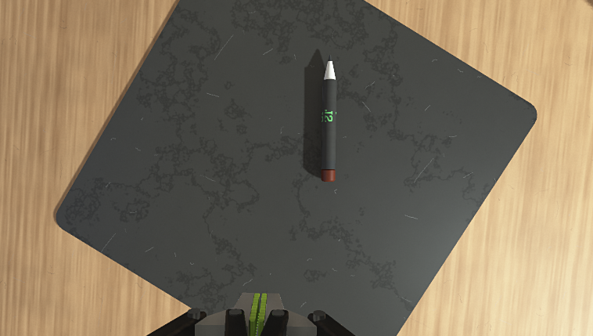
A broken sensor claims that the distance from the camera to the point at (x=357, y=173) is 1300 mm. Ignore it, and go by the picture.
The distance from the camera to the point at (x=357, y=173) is 266 mm.
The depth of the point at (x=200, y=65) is 259 mm.
